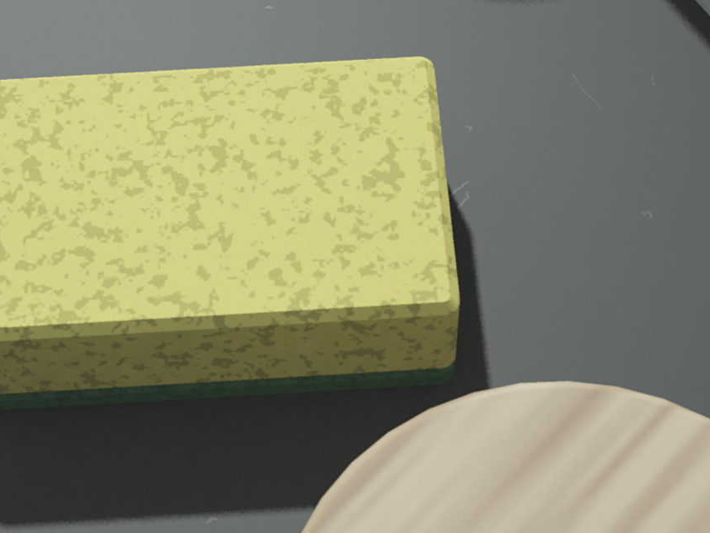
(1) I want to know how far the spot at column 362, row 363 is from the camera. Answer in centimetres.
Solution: 38.5
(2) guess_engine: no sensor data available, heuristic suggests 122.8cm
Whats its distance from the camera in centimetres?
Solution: 38.5
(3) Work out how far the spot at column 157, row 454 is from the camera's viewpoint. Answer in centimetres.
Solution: 38.8
